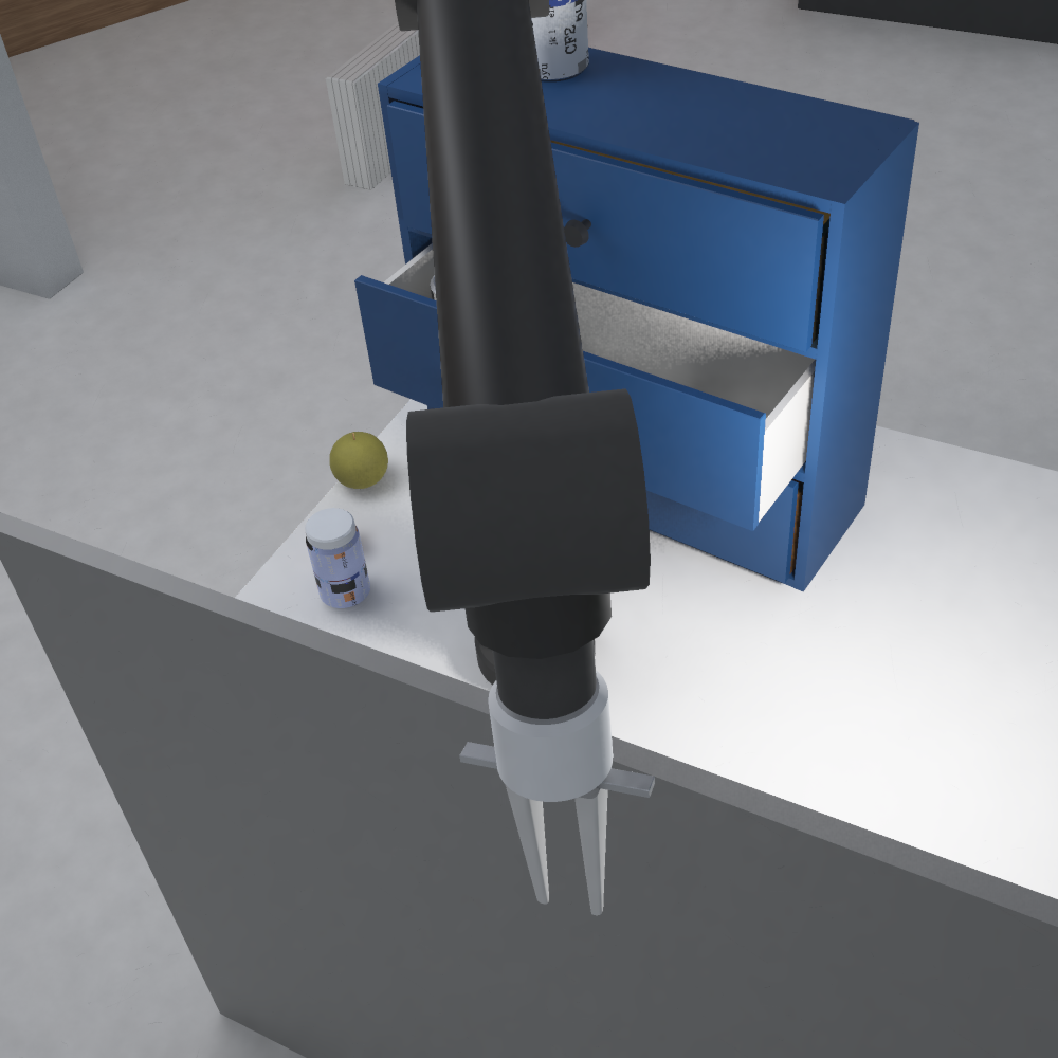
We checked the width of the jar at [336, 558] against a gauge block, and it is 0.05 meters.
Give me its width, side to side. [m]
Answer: 0.05 meters wide.
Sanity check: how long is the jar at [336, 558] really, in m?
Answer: 0.1 meters end to end.
